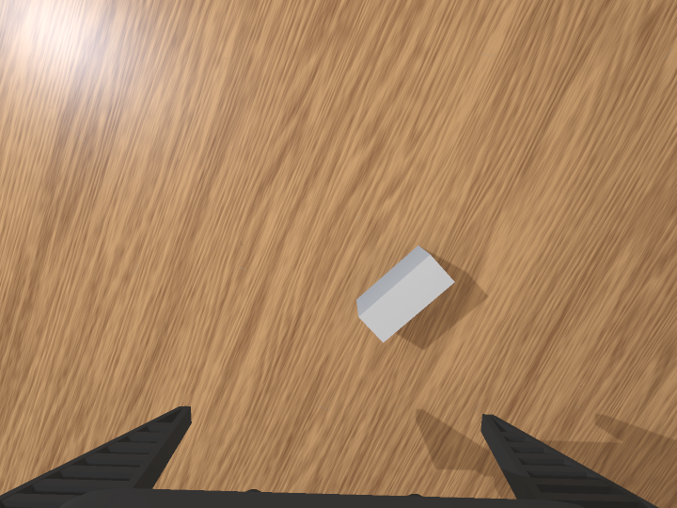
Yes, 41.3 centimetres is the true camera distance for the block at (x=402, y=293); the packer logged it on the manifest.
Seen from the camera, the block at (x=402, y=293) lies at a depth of 41.3 centimetres.
